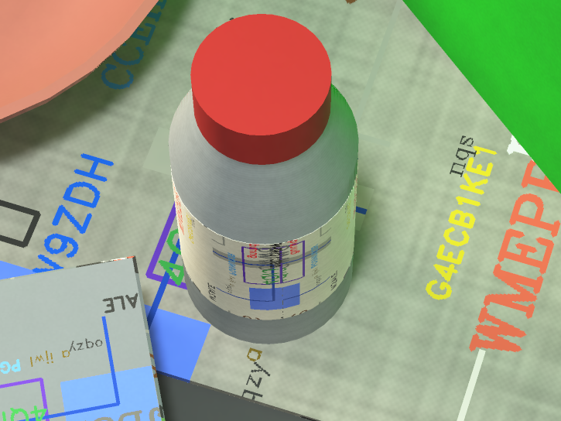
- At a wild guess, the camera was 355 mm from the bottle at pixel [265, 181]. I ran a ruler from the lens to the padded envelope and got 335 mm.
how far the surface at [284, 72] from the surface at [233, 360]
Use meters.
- 0.1 meters
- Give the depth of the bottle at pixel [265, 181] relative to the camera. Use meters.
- 0.455 meters
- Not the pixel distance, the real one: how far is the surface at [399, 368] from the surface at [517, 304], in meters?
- 0.035 meters
